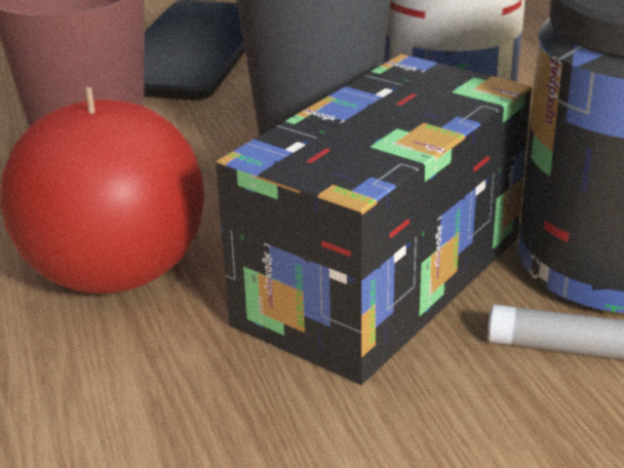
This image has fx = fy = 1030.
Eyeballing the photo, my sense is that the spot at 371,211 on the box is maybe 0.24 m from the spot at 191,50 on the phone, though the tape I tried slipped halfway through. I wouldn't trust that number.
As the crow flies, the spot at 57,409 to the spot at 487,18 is 0.28 m.
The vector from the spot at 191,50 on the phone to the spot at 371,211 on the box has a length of 0.337 m.
